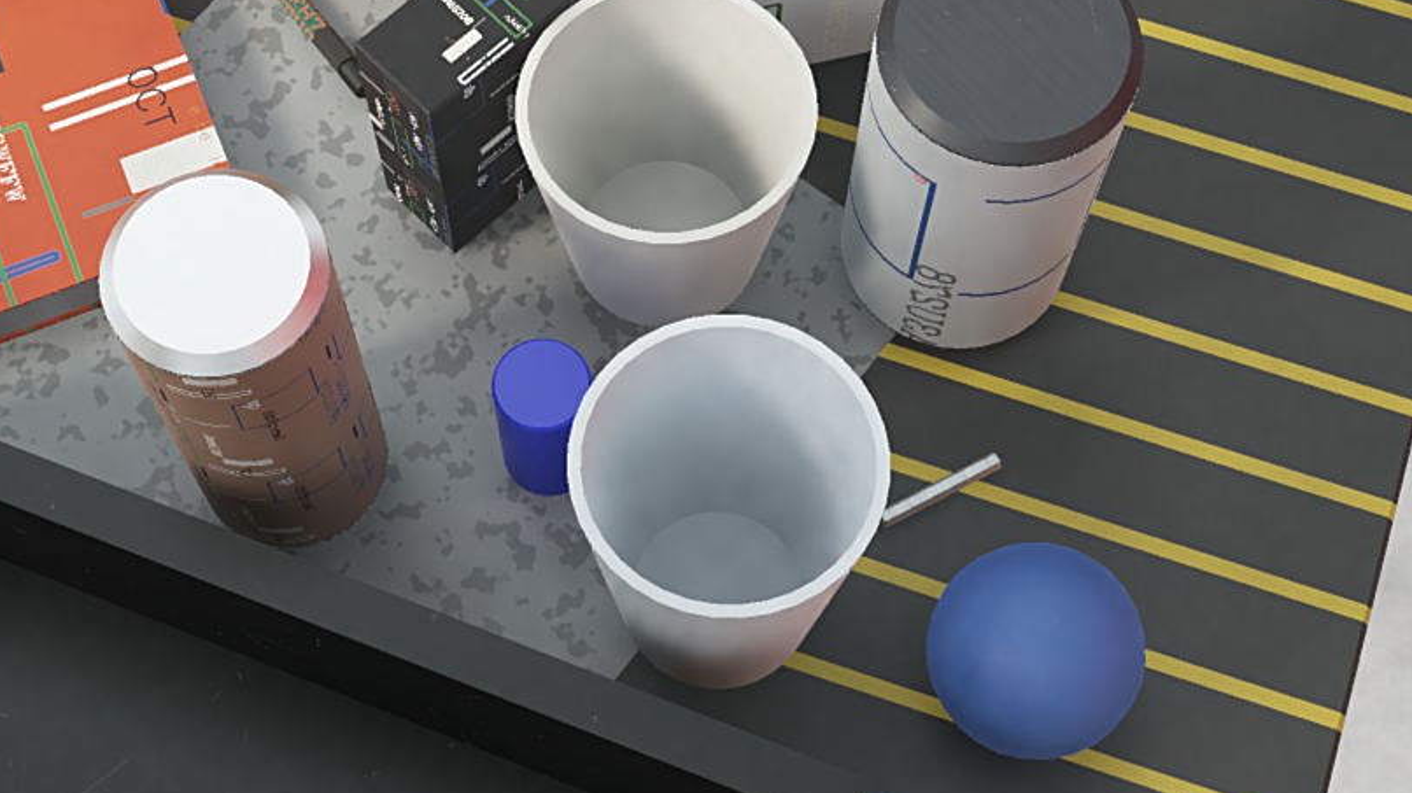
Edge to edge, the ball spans 5.5 cm.
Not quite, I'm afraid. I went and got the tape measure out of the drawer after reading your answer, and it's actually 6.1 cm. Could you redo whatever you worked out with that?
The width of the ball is 6.1 cm.
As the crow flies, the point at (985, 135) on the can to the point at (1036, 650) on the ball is 14.3 cm.
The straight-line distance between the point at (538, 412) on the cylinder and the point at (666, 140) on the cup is 12.5 cm.
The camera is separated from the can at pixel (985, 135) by 61.5 cm.
